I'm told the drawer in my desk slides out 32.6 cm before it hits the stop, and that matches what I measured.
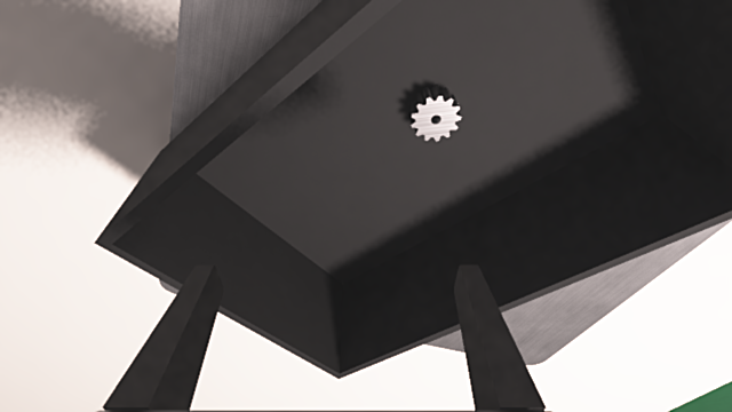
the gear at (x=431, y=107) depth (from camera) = 20.9 cm
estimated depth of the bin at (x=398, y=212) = 27.7 cm
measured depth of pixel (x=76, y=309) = 35 cm
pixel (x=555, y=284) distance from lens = 20.9 cm
